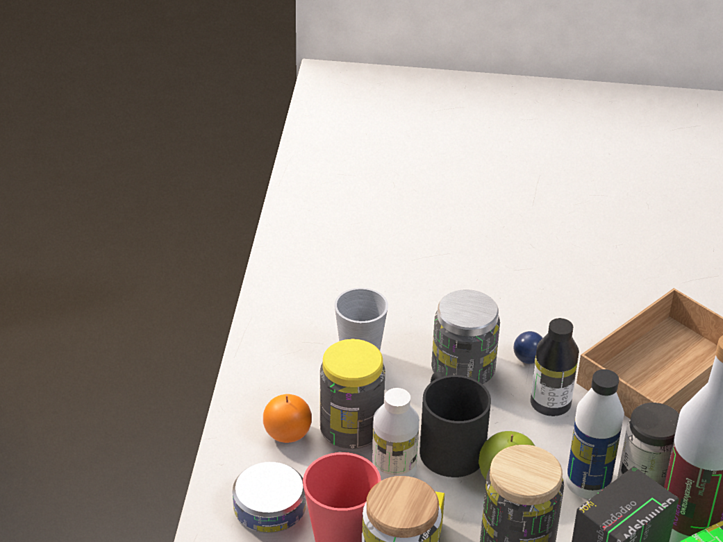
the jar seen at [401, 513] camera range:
1.6 metres
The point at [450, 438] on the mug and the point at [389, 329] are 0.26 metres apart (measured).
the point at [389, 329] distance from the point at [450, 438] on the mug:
0.26 metres
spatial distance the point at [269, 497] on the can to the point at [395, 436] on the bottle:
0.15 metres
